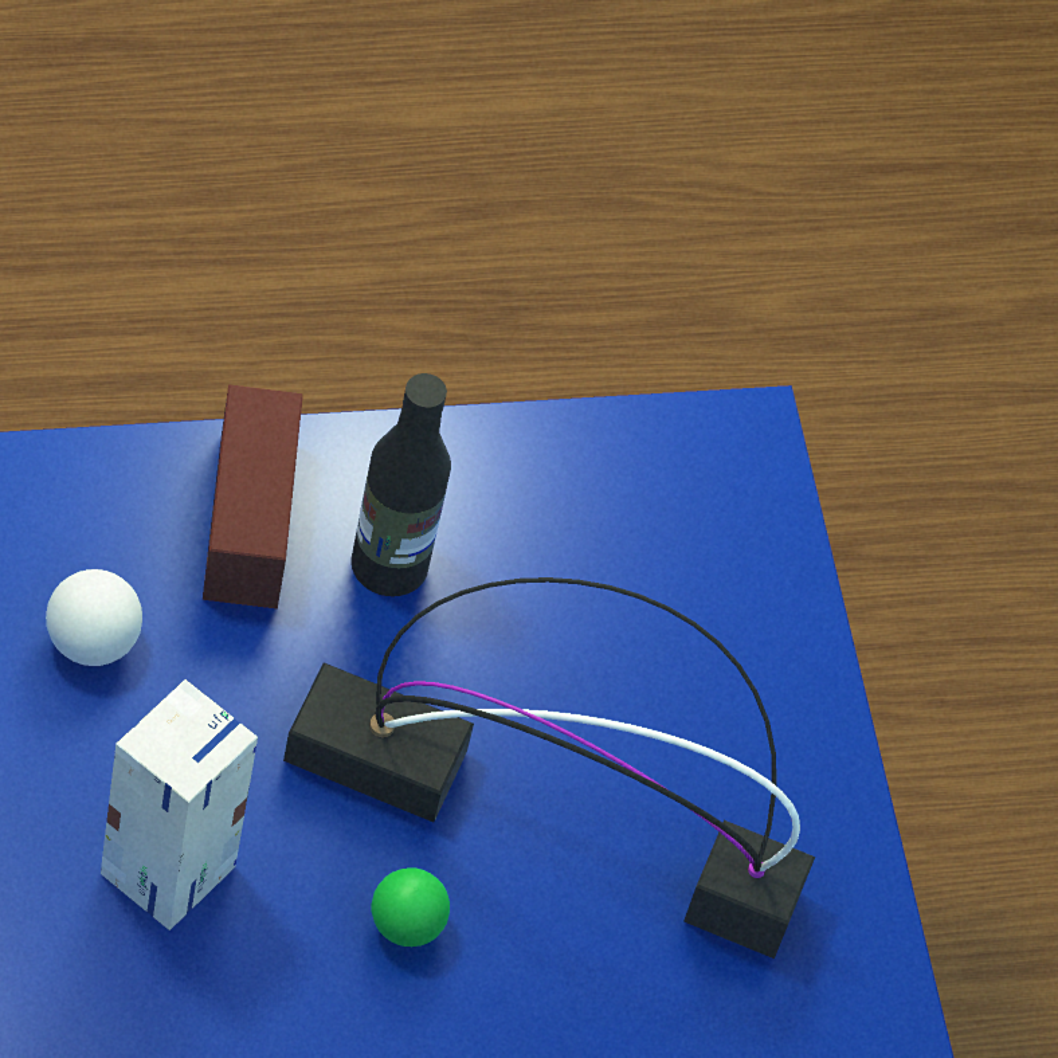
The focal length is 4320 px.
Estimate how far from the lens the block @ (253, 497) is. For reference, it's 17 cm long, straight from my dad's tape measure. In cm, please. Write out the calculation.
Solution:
Real size ≈ 17.0 cm (given)
Edges: (241, 603), (265, 389)
Size in pixels = √((265 − 241)² + (603 − 389)²) = 215 px
Depth = focal length × real size / size in pixels = 4320 × 17.0 / 215 = 341.6 cm
